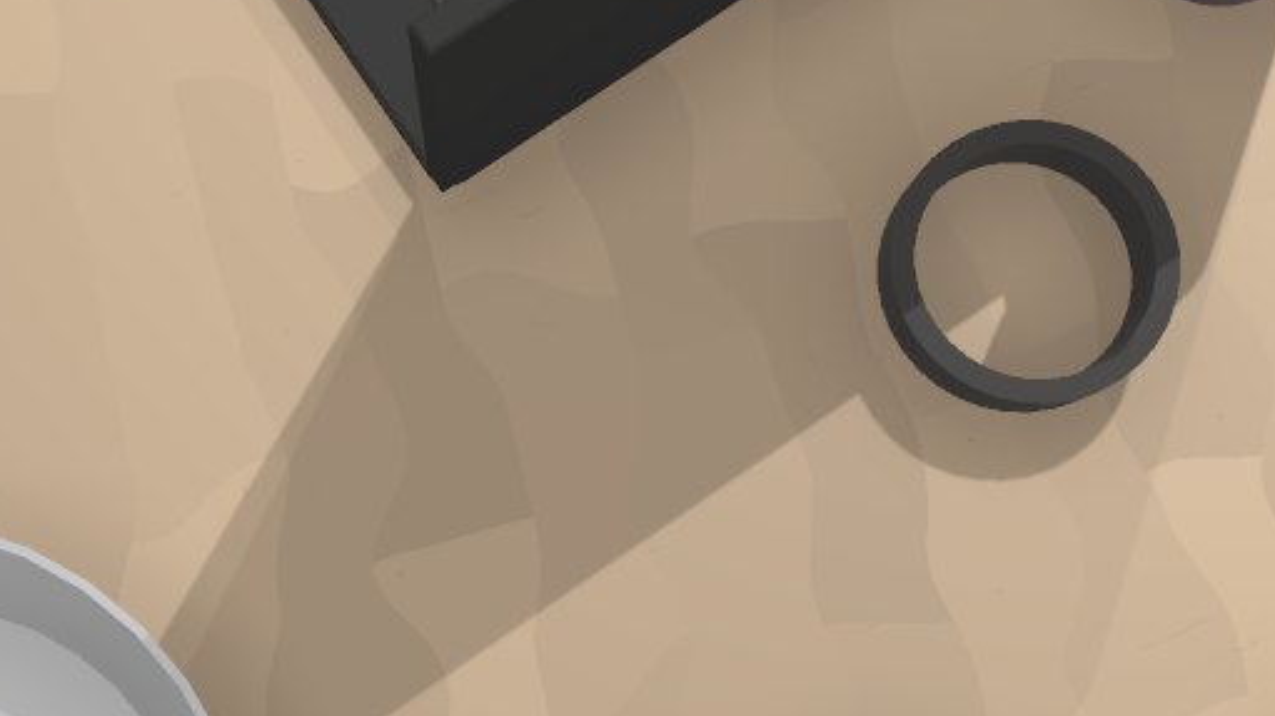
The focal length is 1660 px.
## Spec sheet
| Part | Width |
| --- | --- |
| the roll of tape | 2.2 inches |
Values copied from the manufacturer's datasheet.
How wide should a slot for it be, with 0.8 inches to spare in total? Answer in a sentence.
That comes to 3 inches.
